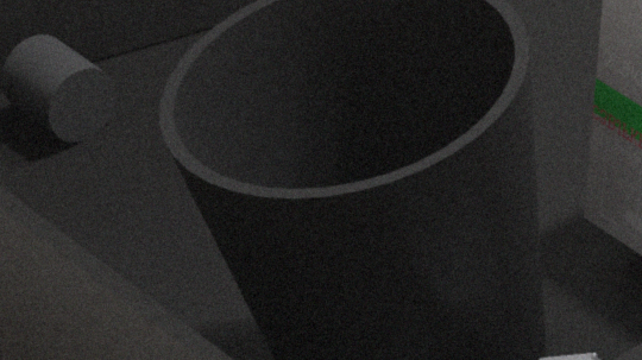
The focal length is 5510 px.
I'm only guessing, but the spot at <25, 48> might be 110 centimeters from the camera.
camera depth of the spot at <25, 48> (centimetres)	125.9
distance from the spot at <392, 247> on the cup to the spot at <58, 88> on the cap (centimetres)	16.7
